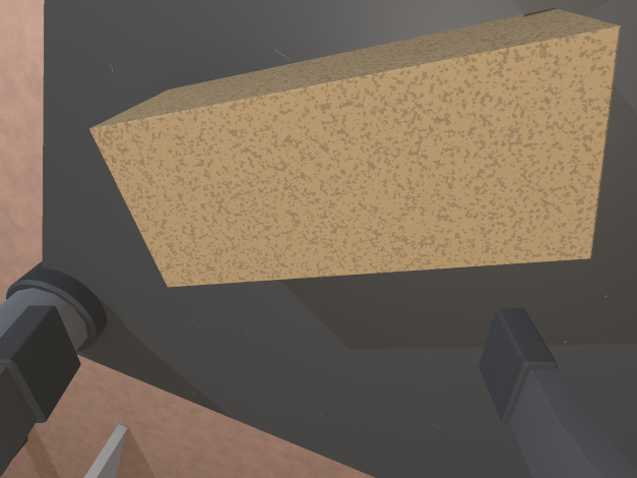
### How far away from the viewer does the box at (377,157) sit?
18.8 centimeters.

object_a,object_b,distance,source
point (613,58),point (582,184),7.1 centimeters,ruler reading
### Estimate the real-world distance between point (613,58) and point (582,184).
7.1 centimeters.

